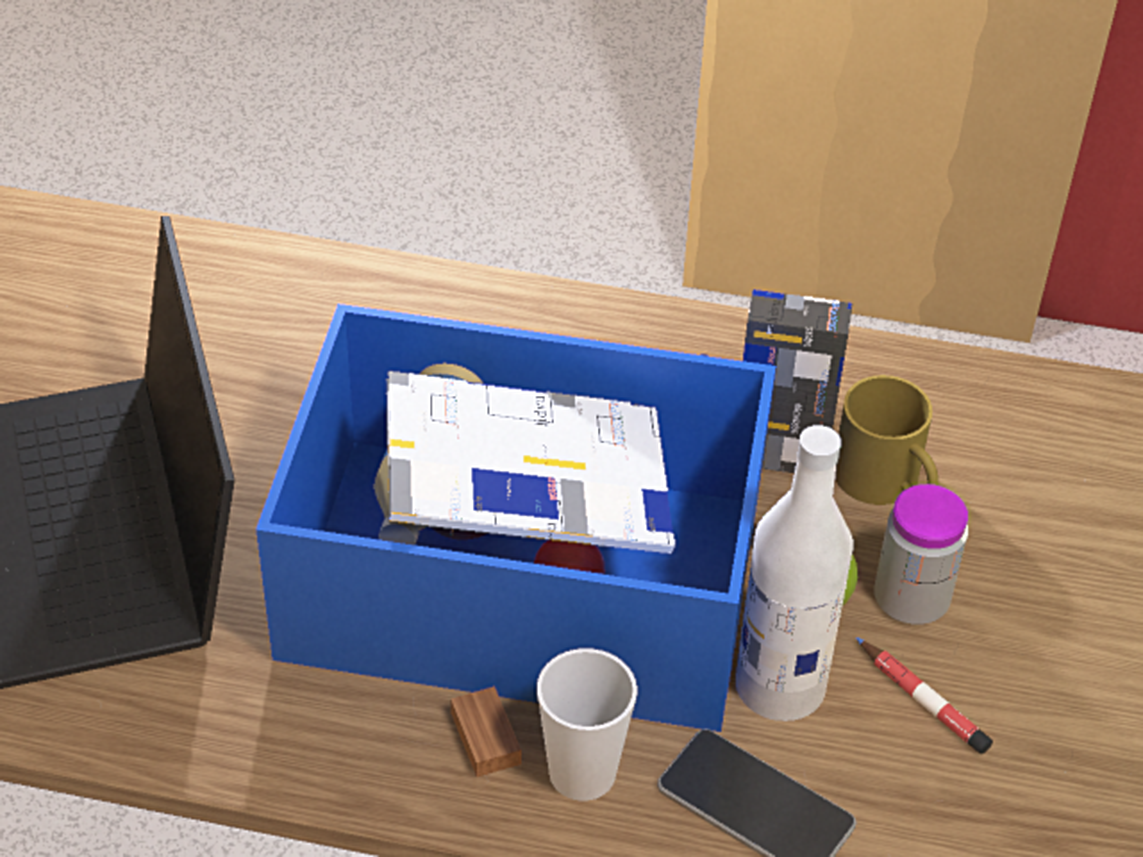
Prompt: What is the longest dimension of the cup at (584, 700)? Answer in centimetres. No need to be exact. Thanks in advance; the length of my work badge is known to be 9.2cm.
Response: 12cm.

